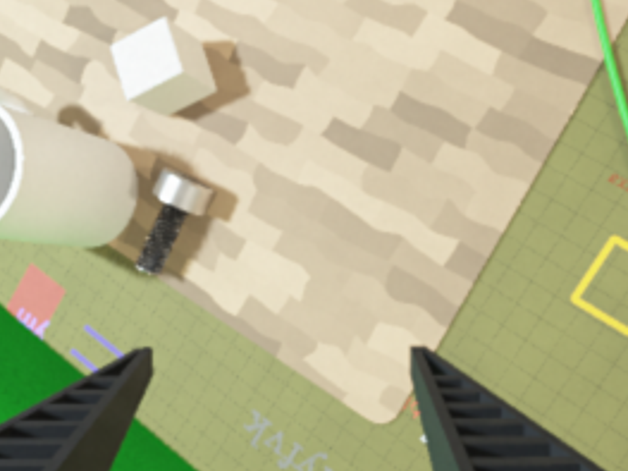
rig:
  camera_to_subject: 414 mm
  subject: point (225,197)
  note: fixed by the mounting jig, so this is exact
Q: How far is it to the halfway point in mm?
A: 207 mm
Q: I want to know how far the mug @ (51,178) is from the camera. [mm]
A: 363 mm
